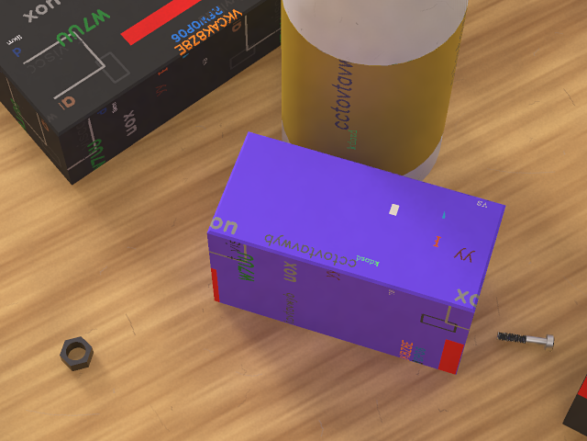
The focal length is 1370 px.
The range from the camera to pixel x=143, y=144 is 50 centimetres.
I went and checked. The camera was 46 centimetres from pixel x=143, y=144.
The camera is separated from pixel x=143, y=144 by 46 centimetres.
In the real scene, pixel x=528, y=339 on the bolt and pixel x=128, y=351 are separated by 12 centimetres, point to point.
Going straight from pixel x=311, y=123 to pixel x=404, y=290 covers 7 centimetres.
